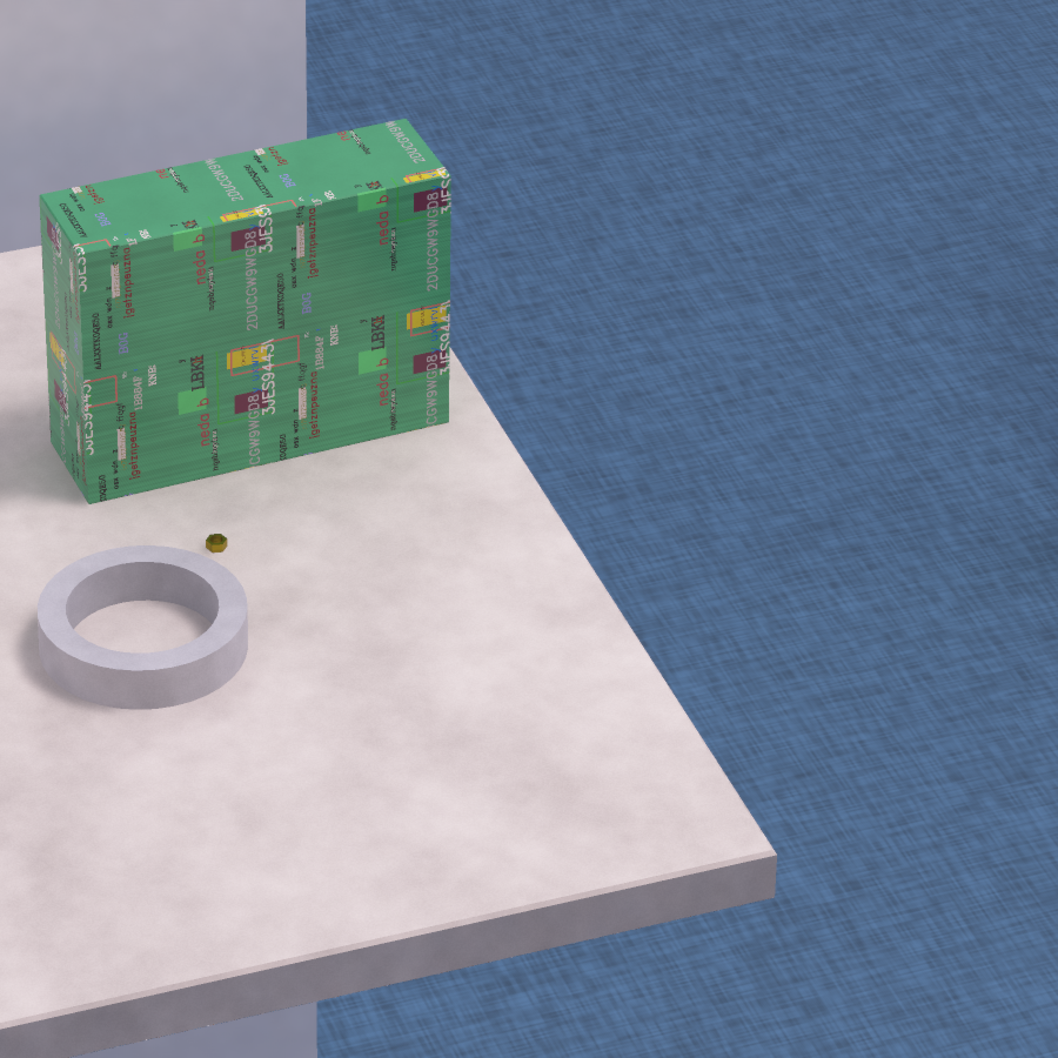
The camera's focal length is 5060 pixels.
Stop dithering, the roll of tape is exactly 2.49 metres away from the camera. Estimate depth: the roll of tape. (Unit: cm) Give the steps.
Depth = 249.0 cm (your figure)
There's nothing to calculate: the depth is 249.0 cm.
